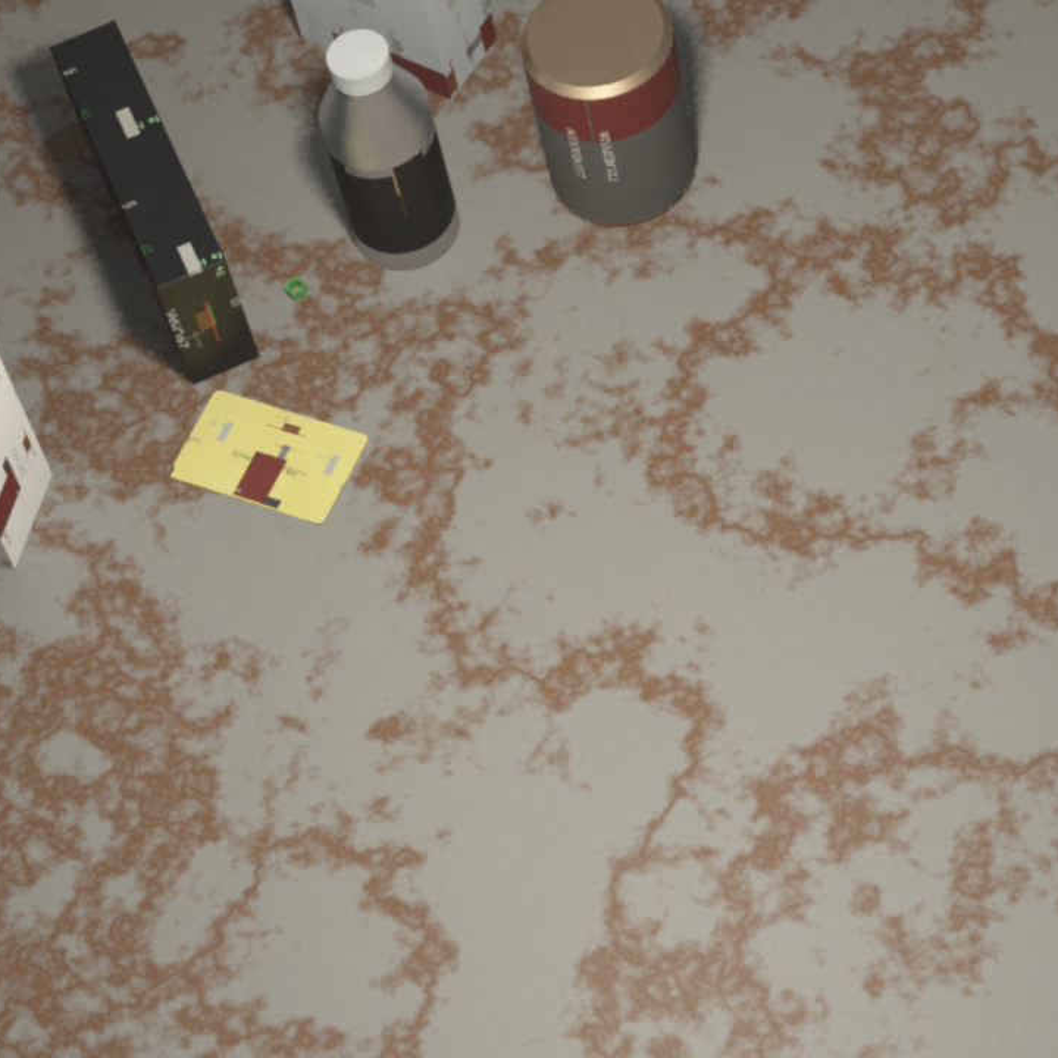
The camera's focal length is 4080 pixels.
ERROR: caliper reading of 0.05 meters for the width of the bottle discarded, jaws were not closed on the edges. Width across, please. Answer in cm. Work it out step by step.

Depth ~ 197.6 cm
Opposite edges: (333, 164), (437, 134)
Size in pixels = sqrt((437 - 333)**2 + (164 - 134)**2) = 108 px
Physical size = depth * size in pixels / focal length = 197.6 * 108 / 4080 = 5.2 cm
